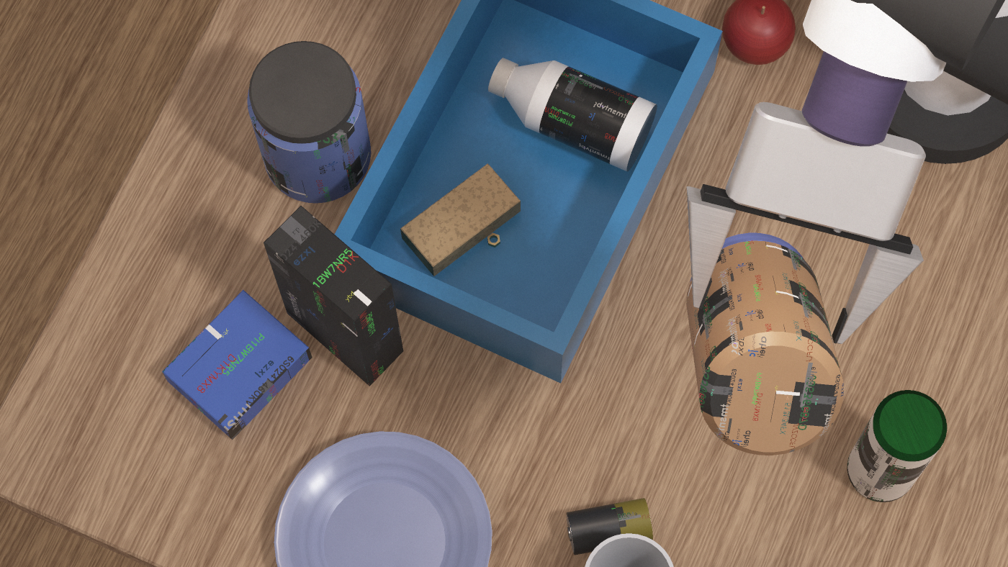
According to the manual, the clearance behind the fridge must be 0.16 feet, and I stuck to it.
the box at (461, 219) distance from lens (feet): 5.4
